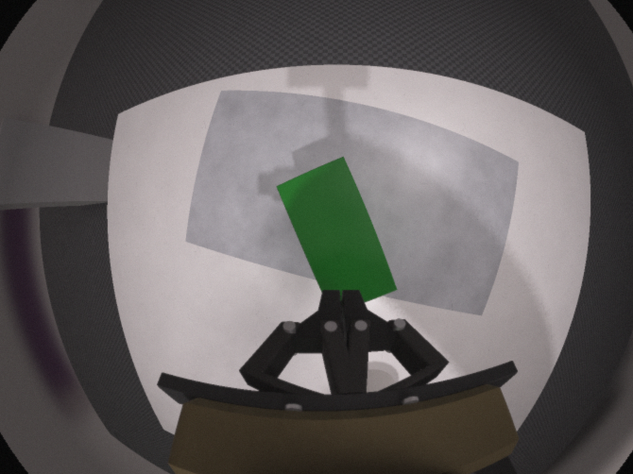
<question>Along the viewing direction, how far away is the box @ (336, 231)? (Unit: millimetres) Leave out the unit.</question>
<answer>151</answer>
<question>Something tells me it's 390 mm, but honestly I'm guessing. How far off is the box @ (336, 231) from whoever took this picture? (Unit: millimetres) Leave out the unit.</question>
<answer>151</answer>
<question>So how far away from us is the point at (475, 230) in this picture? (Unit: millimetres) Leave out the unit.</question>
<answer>227</answer>
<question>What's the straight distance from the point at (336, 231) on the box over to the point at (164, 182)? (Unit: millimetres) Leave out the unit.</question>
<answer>266</answer>
